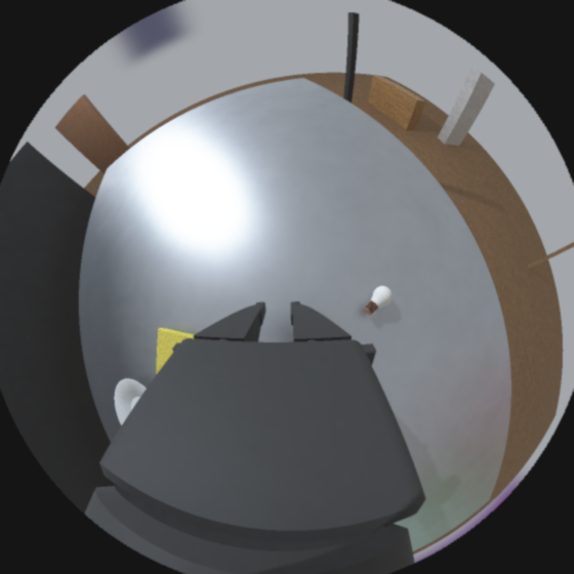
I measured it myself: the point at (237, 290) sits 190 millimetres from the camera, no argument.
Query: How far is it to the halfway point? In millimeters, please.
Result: 95 millimetres
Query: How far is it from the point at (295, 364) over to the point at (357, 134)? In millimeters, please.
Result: 353 millimetres
